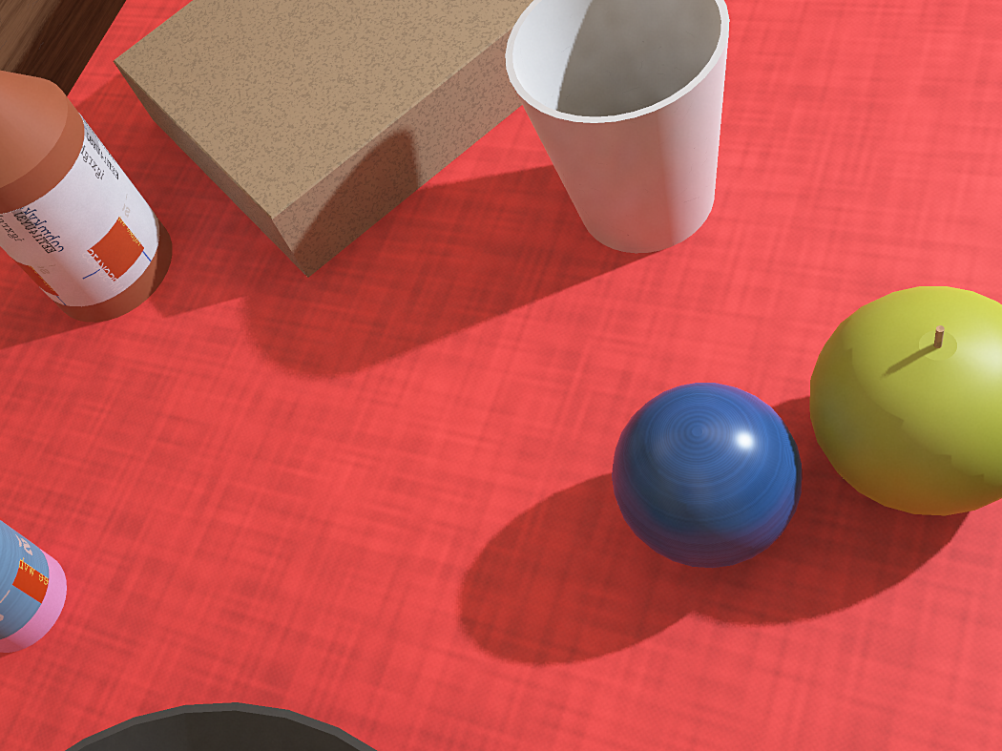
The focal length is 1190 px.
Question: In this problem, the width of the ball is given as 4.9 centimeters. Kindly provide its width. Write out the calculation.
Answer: Real size = 4.9 cm (as stated)
No estimate is needed, so the answer is 4.9 cm.
